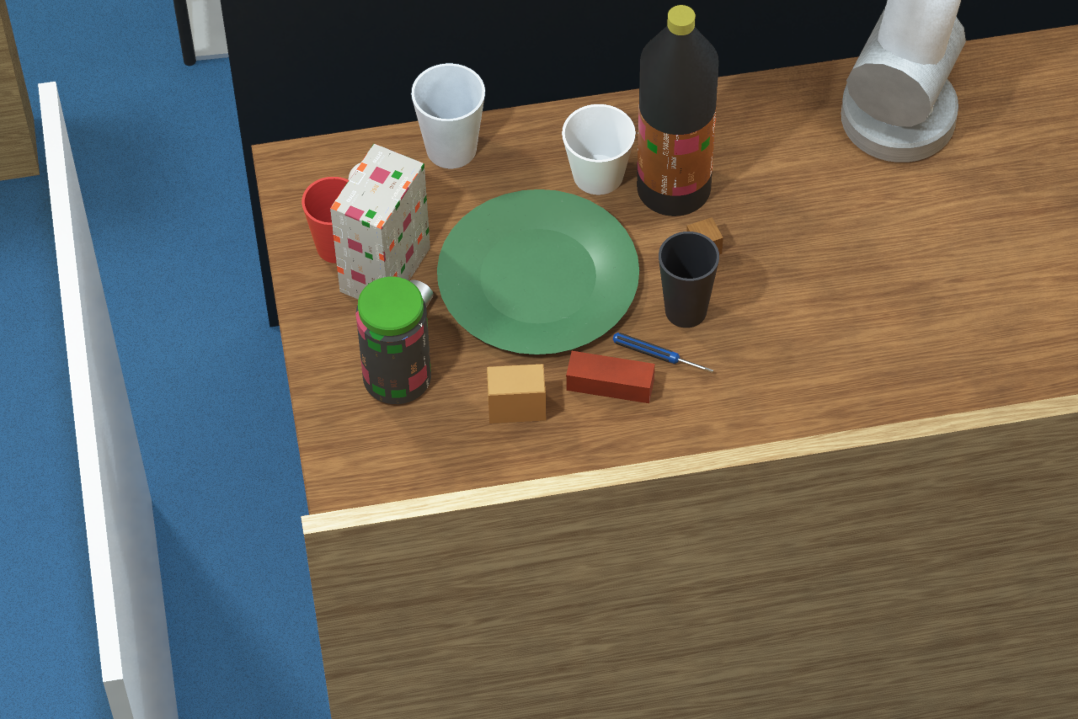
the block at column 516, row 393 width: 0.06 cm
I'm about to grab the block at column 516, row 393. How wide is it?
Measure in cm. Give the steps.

0.06 cm can't be right, so I'll go by the picture.
Distance ≈ 332.3 cm
Endpoints: (487, 395), (545, 392)
Span in the image = √((545 - 487)² + (395 - 392)²) = 58 px
Focal length ≈ 3000 px
True span = distance × span in the image / focal length = 332.3 × 58 / 3000 = 6.4 cm
